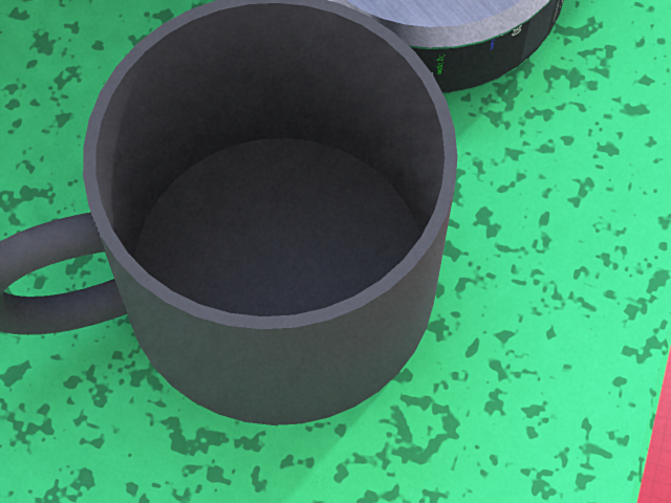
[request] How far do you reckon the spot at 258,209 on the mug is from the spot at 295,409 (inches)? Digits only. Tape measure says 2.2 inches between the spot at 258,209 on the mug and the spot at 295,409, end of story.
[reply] 2.2
